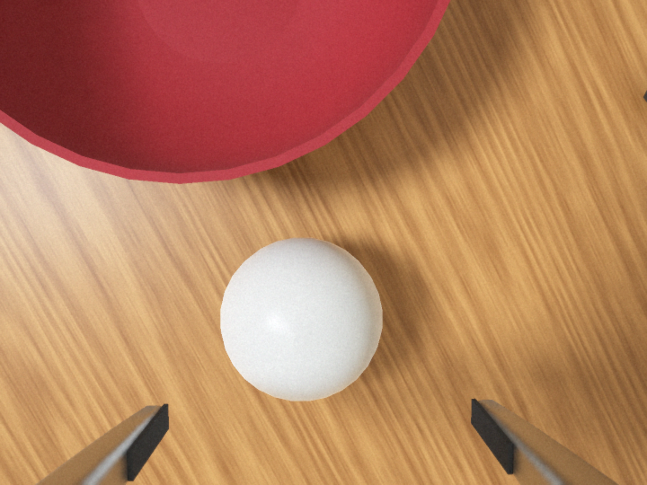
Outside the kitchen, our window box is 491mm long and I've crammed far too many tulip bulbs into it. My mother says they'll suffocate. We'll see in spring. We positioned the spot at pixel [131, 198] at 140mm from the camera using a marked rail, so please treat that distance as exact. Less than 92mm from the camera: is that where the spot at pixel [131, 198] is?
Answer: Nope.
